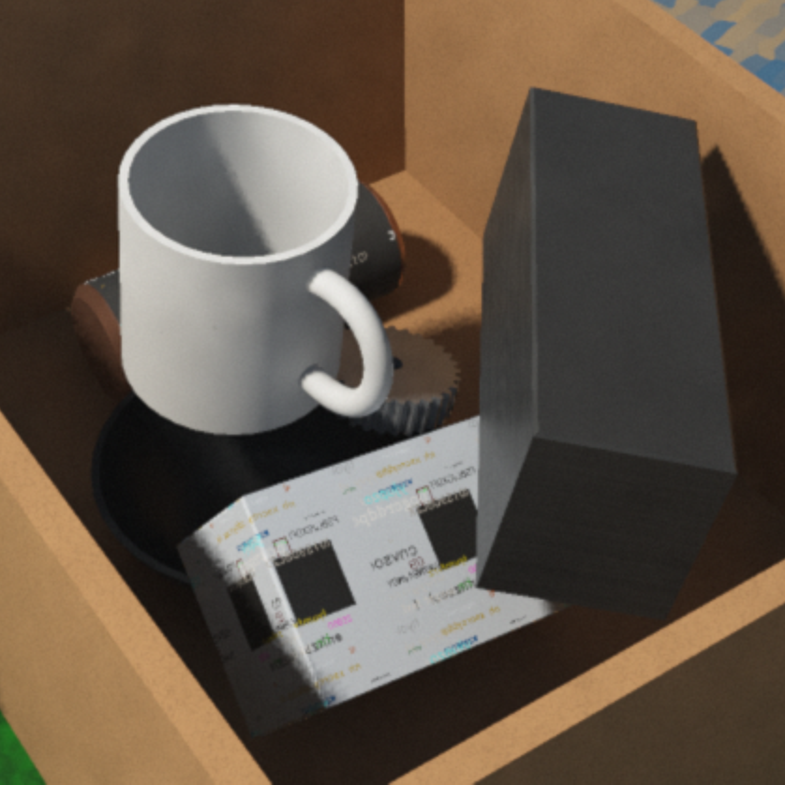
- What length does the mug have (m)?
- Roughly 0.116 m
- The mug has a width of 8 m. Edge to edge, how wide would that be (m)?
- That 8 m doesn't fit this picture. I'd estimate 0.08 m.
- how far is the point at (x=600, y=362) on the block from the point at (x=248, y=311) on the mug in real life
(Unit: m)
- Roughly 0.134 m
